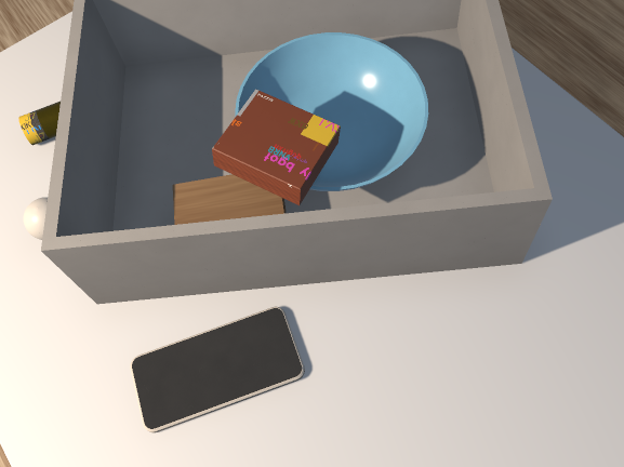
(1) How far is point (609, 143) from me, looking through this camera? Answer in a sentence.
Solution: Its depth is about 66.3 centimeters.
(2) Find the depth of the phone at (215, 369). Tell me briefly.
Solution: 58.5 centimeters or so.
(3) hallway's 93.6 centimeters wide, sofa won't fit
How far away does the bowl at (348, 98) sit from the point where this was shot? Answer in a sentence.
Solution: It's 68 centimeters away.
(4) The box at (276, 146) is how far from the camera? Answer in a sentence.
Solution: I'd estimate 57.1 centimeters.
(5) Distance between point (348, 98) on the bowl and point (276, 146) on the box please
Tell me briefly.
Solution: Straight line: 14.3 centimeters.
